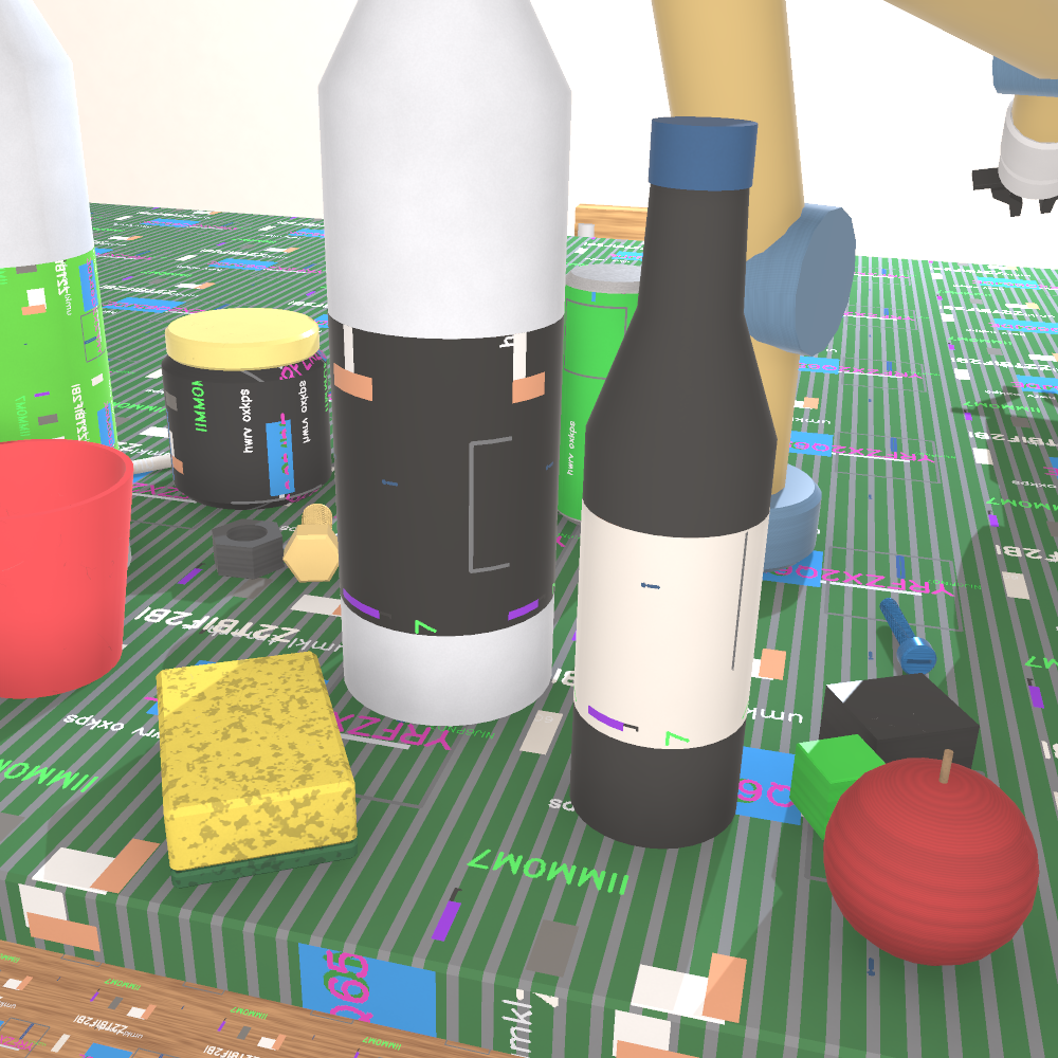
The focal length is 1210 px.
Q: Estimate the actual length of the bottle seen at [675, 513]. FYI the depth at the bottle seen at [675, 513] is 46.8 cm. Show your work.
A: Depth ≈ 46.8 cm (given)
Edges: (661, 847), (696, 116)
Apparent size = √((696 - 661)² + (847 - 116)²) = 732 px
Real size = depth · apparent size / focal length = 46.8 · 732 / 1210 = 28.3 cm
